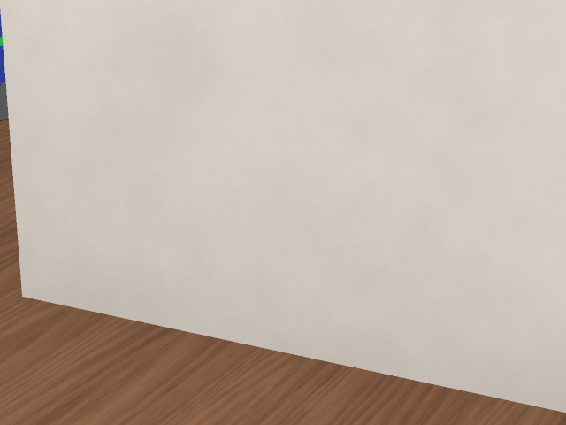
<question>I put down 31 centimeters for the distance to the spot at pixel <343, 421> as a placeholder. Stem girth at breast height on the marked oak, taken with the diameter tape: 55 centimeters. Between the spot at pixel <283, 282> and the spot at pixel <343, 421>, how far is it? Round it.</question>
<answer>7 centimeters</answer>
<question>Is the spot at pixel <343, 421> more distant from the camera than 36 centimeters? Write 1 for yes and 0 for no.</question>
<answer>1</answer>
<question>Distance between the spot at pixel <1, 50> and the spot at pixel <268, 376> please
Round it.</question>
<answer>38 centimeters</answer>
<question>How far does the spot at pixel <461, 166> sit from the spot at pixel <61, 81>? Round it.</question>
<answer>17 centimeters</answer>
